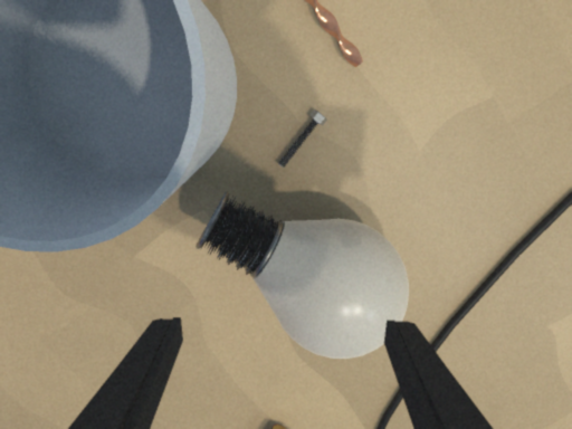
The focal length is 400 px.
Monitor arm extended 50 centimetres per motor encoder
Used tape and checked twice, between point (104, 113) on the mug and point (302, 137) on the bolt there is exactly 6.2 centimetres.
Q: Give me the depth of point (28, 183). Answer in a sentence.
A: That's 9.9 centimetres.
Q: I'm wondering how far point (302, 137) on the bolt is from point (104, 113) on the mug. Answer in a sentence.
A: That's given as 6.2 centimetres.
